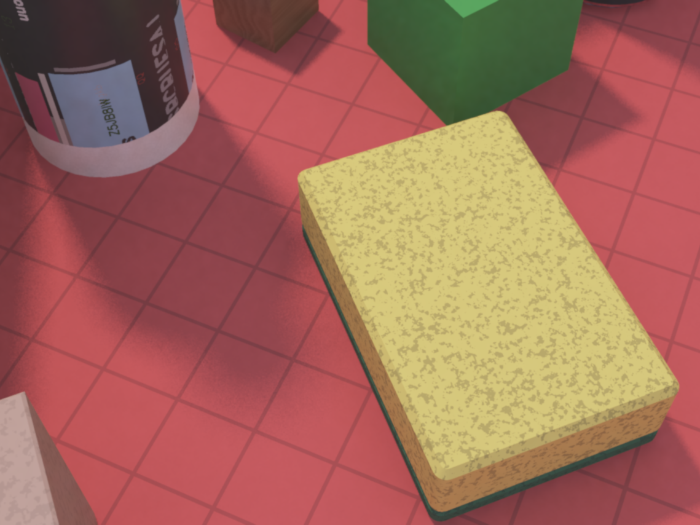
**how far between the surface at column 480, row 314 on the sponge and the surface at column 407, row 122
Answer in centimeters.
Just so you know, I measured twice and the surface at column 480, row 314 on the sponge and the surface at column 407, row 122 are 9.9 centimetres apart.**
9.9 centimetres

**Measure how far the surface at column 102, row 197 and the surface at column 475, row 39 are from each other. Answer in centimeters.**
12.6 centimetres

